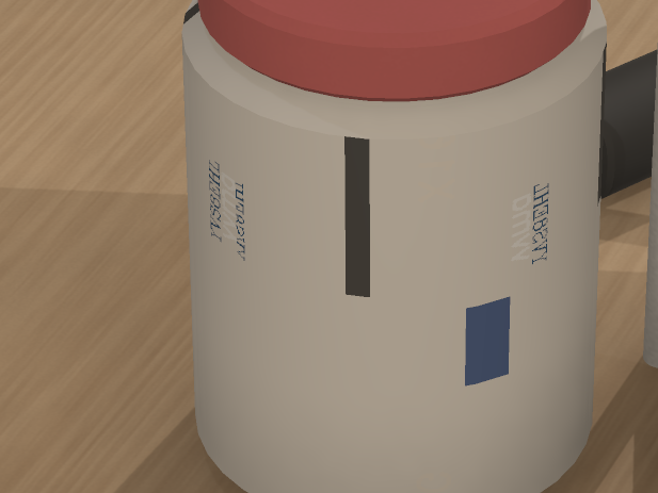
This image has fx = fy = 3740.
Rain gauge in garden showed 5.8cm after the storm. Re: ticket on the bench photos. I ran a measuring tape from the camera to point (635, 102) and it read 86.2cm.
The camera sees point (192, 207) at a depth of 75.4cm.
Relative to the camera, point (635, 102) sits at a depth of 86.2cm.
